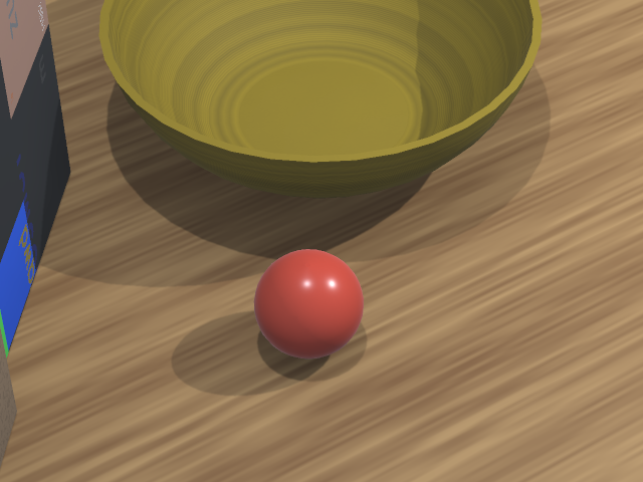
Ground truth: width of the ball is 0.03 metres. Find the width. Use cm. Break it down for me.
Actual size ≈ 3.0 cm, as given
There's nothing to calculate: the width is 3.0 cm.
